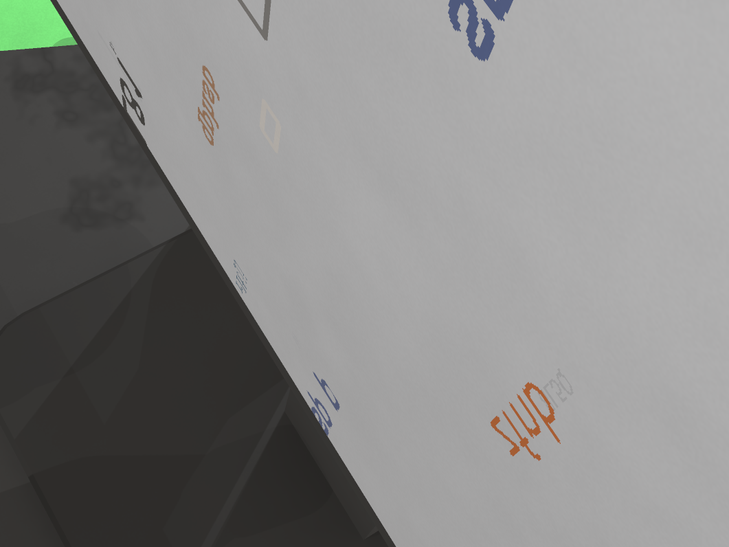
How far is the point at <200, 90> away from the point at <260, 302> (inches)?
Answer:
2.9 inches
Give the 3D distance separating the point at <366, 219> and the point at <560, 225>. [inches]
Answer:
2.6 inches
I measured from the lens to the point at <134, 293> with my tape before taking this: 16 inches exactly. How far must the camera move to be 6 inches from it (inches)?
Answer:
10 inches
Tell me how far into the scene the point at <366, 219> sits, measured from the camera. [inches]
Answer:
7.9 inches
